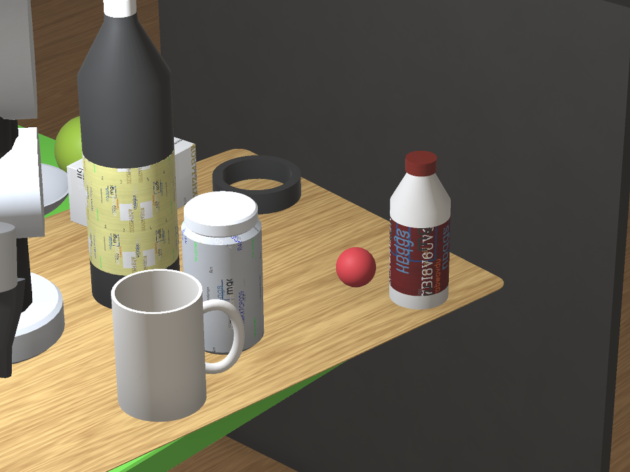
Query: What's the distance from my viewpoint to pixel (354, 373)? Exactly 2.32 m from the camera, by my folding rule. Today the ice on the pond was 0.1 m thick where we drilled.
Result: 2.32 m
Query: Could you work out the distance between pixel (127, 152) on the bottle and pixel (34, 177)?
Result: about 0.1 m
